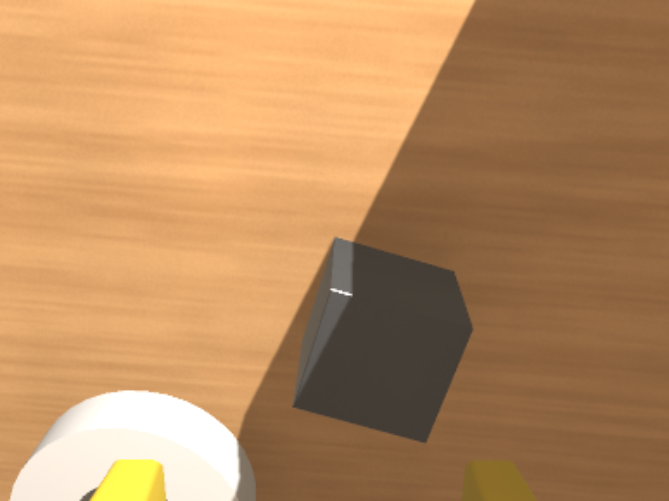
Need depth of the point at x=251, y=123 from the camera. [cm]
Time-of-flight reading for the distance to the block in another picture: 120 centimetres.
Roughly 18 centimetres.
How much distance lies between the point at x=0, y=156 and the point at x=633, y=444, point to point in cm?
About 19 centimetres apart.
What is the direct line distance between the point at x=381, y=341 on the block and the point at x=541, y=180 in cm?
Straight line: 6 centimetres.
